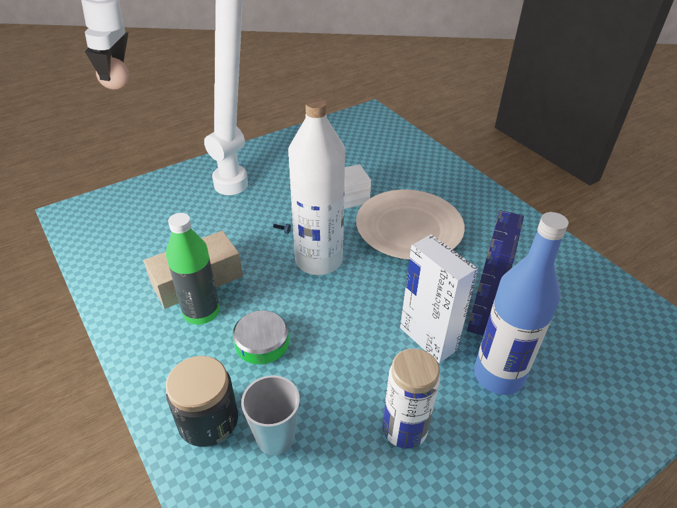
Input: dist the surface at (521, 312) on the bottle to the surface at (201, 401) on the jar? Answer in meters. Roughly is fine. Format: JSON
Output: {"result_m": 0.41}
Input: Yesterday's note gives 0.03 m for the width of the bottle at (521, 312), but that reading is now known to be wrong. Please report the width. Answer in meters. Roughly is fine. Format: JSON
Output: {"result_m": 0.07}
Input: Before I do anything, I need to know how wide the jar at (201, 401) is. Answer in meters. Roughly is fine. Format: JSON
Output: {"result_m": 0.08}
